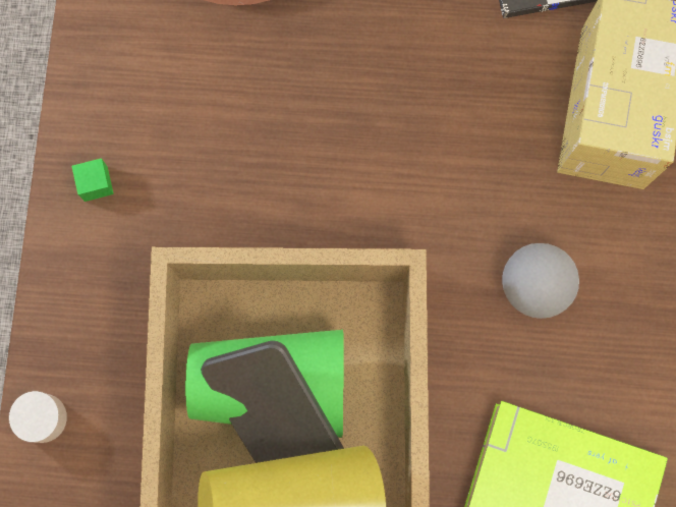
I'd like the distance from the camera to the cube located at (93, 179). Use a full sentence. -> The distance between the lens and the cube located at (93, 179) is 0.877 meters.
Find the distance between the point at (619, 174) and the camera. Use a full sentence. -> Seen from the camera, the point at (619, 174) lies at a depth of 0.876 meters.
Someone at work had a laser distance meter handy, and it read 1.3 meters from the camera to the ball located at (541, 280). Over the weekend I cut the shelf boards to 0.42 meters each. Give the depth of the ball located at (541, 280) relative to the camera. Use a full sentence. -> Relative to the camera, the ball located at (541, 280) sits at a depth of 1.3 meters.
